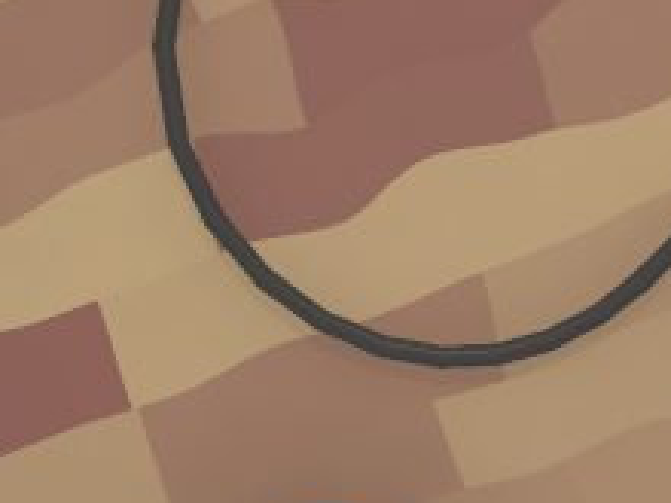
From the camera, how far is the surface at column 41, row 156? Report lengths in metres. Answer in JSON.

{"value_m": 0.363}

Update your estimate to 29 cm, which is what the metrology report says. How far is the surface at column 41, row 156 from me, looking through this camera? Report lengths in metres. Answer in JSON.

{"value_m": 0.29}

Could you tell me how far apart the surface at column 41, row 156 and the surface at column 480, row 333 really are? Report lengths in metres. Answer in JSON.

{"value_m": 0.103}

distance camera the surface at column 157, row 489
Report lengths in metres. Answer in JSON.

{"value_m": 0.285}

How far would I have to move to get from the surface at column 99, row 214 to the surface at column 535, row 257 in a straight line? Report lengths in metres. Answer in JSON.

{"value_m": 0.095}

